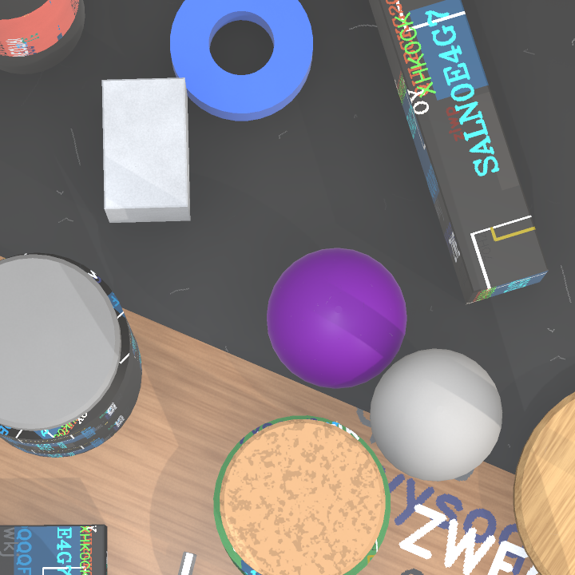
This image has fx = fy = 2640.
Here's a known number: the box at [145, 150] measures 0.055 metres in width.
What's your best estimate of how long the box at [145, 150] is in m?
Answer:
0.094 metres
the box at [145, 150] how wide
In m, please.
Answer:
0.055 metres
